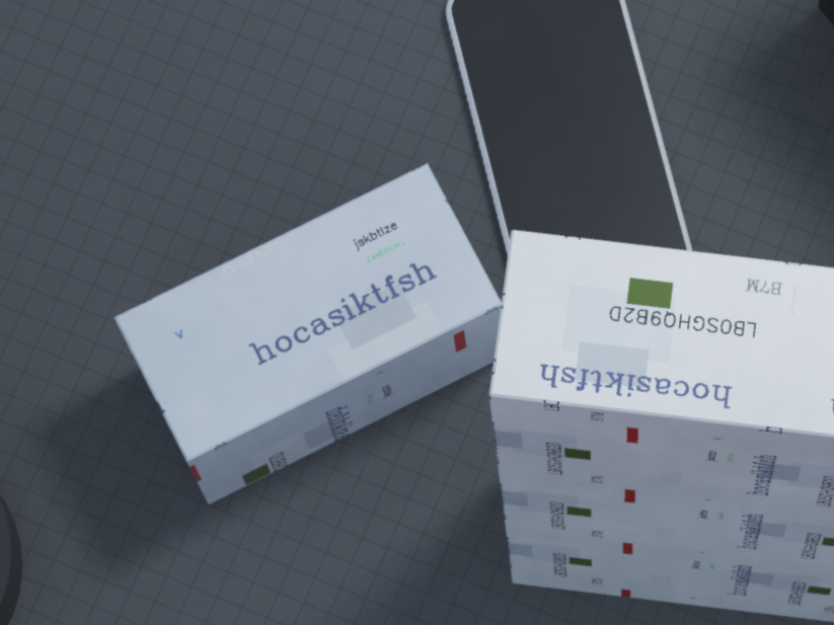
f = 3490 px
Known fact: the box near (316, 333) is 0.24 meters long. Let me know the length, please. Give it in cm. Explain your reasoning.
True size = 24.0 cm (your figure)
No estimate is needed, so the answer is 24.0 cm.
